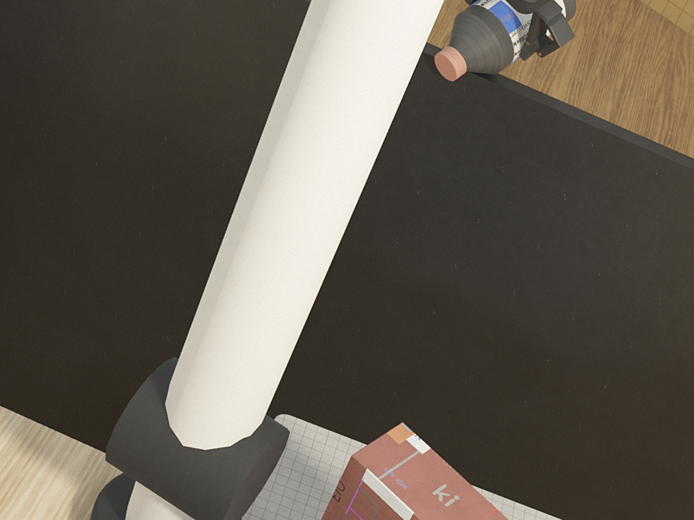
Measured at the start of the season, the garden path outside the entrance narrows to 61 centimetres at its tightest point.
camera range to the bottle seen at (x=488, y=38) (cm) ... 131
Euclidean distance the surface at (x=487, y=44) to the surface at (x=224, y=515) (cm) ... 51
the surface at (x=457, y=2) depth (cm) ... 361
